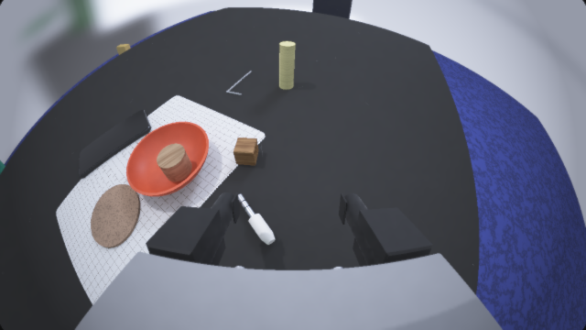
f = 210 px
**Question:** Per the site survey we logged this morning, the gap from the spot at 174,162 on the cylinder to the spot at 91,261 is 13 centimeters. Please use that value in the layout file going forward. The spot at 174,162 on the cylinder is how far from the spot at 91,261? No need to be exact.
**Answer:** 13 centimeters.

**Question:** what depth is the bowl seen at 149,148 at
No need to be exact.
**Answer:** 18 centimeters.

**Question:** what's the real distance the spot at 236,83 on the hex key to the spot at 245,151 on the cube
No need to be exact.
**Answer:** 15 centimeters.

